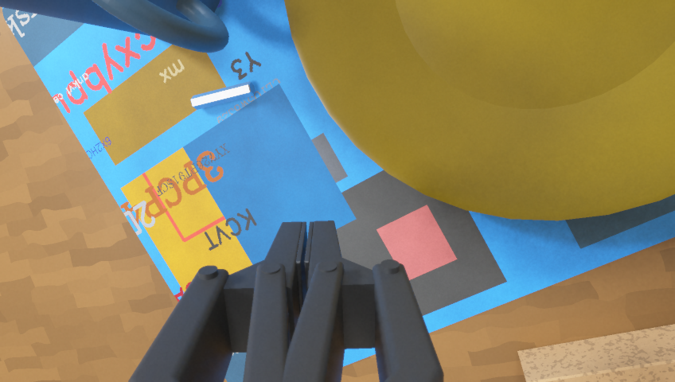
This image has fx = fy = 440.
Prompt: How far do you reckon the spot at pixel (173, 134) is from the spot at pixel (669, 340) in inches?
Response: 10.4

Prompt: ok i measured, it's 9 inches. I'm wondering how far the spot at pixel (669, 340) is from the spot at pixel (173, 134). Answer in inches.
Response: 9

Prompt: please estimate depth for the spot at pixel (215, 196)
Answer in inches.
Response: 8.4

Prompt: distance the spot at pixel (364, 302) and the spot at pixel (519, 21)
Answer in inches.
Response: 5.1

